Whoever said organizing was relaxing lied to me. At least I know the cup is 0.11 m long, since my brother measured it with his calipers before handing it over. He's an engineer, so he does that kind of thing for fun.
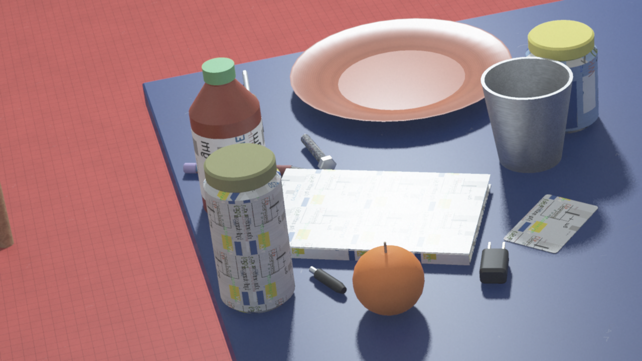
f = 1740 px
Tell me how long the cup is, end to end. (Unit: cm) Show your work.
Actual span = 11.0 cm (from the question)
So the length is 11.0 cm.
